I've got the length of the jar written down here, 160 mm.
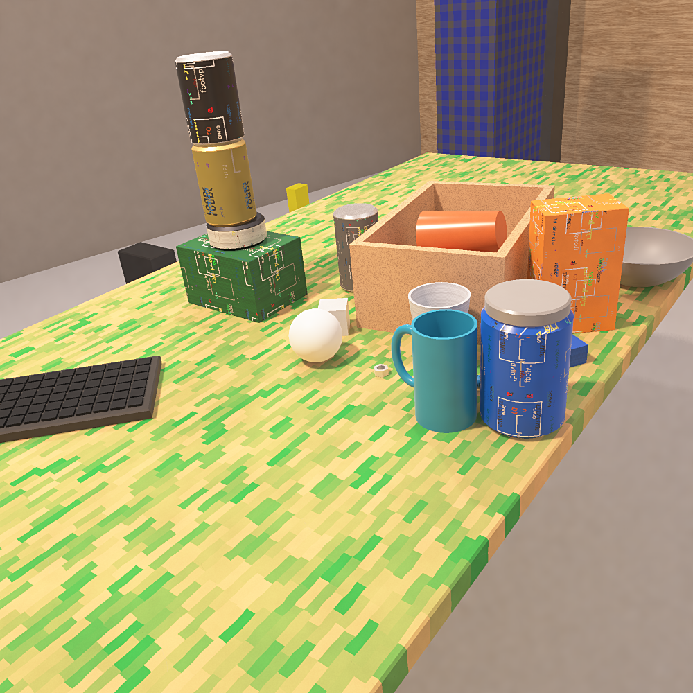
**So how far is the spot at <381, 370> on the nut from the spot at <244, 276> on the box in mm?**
267 mm

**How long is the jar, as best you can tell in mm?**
160 mm

